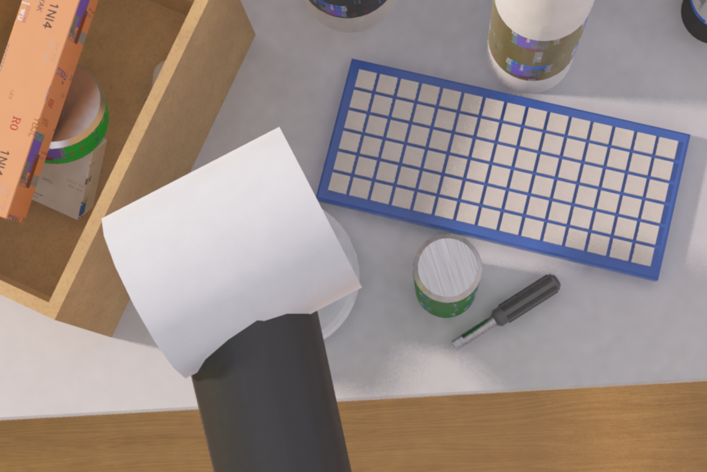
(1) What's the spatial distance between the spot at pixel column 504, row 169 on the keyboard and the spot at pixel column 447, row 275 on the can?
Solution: Somewhere around 166 millimeters.
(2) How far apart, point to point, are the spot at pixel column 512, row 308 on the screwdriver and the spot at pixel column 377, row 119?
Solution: 202 millimeters or so.
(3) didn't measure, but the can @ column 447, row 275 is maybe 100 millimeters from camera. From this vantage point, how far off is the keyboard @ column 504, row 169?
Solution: About 1094 millimeters.
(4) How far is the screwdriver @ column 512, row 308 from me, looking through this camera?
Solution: The screwdriver @ column 512, row 308 sits about 1075 millimeters away.
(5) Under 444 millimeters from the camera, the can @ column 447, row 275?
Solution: No
